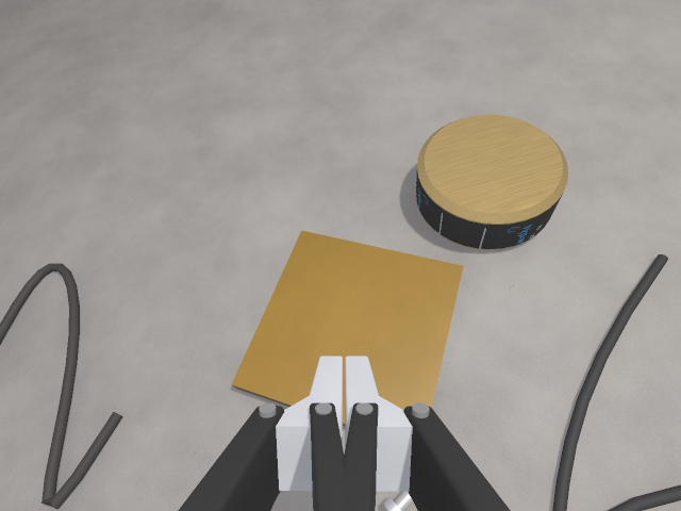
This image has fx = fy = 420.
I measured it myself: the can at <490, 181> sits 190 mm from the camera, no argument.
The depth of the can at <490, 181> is 190 mm.
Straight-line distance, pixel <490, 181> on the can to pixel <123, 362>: 188 mm.
